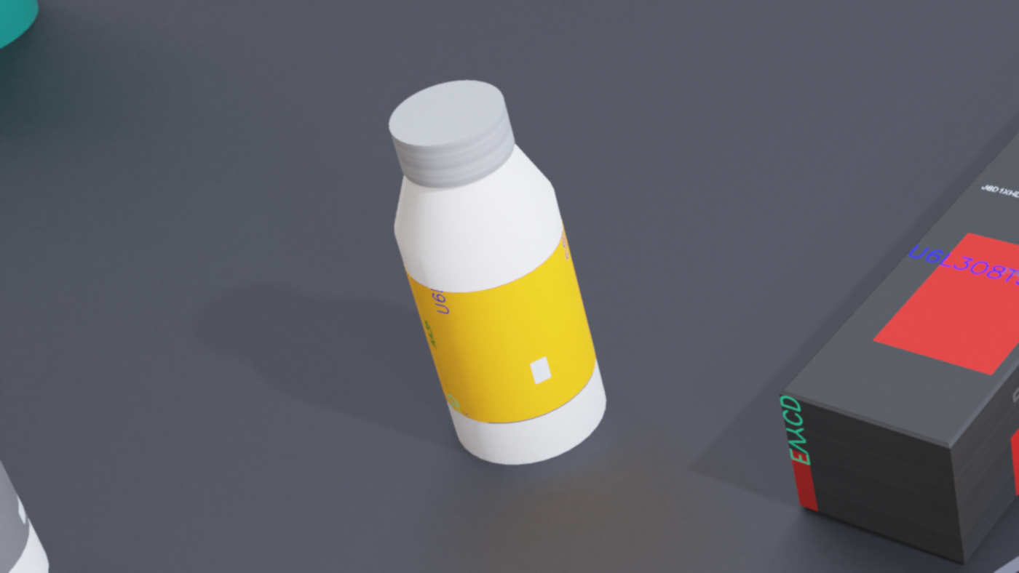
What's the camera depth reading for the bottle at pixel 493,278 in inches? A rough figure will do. 21 inches
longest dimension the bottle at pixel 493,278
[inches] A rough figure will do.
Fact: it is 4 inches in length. 4 inches
